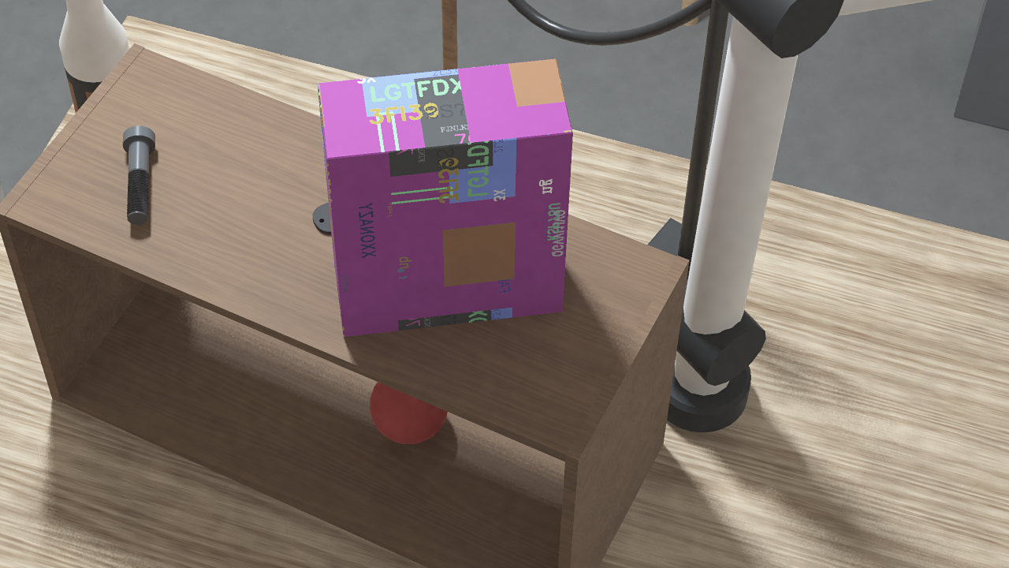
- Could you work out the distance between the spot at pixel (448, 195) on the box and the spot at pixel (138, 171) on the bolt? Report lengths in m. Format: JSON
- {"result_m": 0.3}
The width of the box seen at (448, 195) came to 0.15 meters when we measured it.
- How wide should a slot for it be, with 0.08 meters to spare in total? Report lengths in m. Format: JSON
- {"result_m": 0.23}
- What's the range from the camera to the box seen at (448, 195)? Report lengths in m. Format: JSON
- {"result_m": 1.23}
